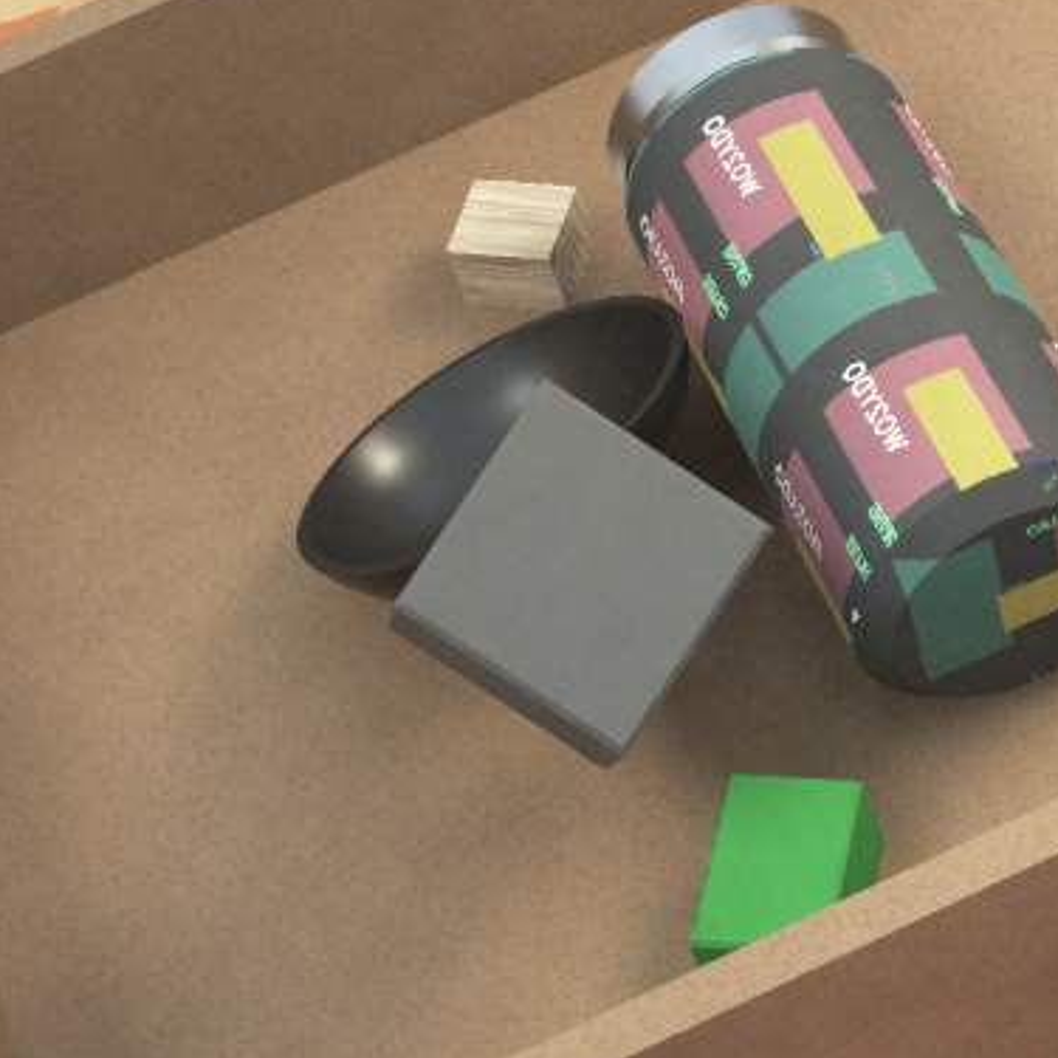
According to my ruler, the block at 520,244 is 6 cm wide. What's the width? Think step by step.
Actual size ≈ 6.0 cm (as stated)
So the width is 6.0 cm.
